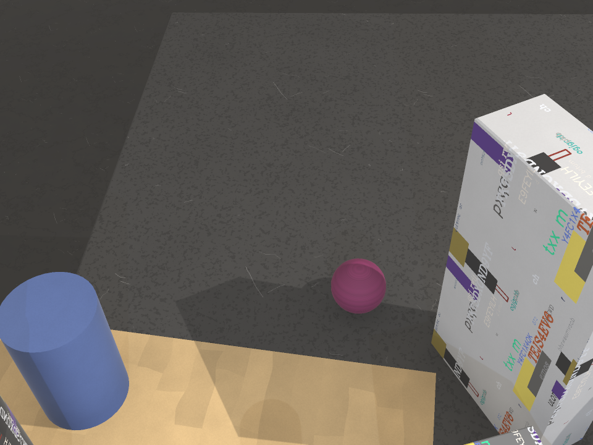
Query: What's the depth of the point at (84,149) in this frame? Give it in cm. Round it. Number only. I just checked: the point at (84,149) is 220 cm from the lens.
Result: 220
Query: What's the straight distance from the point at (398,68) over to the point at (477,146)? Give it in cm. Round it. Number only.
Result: 43
